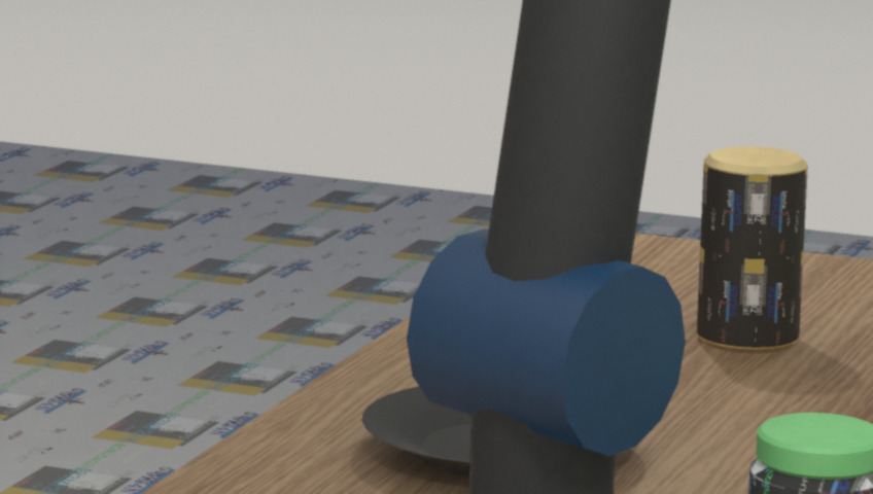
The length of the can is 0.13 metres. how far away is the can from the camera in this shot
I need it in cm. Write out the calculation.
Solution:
Actual span ~ 13.0 cm (from the question)
Endpoints: (746, 352), (756, 146)
Span in the image = sqrt((756 - 746)**2 + (352 - 146)**2) = 206 px
Focal length ~ 3240 px
Distance = focal length * actual span / span in the image = 3240 * 13.0 / 206 = 204.5 cm
